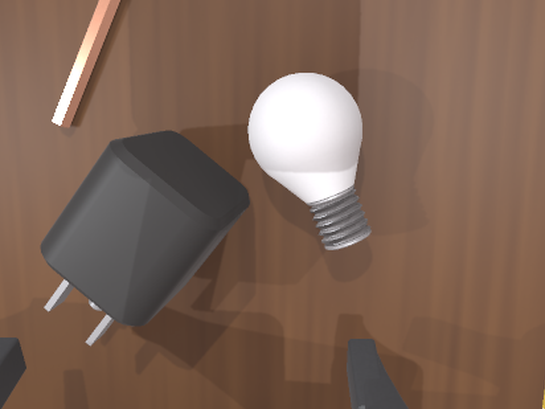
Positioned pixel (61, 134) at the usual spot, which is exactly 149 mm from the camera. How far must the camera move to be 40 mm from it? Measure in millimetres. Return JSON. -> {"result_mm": 109}
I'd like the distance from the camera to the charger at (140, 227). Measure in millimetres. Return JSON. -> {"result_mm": 109}
